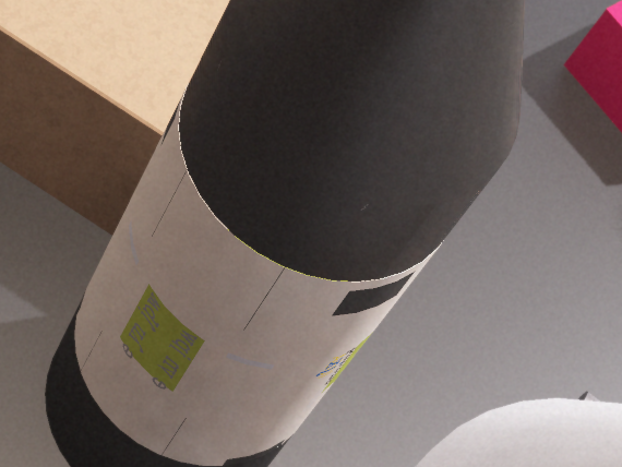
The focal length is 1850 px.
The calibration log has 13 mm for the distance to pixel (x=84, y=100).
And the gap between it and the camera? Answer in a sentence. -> Roughly 571 mm. The 13 mm figure must have the wrong number or unit.
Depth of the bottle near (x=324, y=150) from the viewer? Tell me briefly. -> Maybe 414 mm.
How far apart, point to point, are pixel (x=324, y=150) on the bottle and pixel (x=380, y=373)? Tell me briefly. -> About 220 mm apart.
